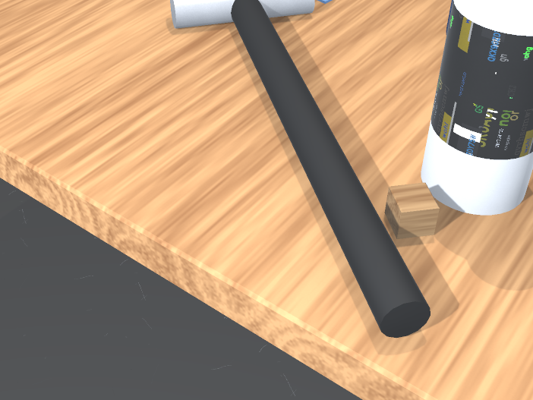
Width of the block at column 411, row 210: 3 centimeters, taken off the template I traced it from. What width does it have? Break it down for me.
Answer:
True span ≈ 3.0 cm (your figure)
Answer: 3.0 cm
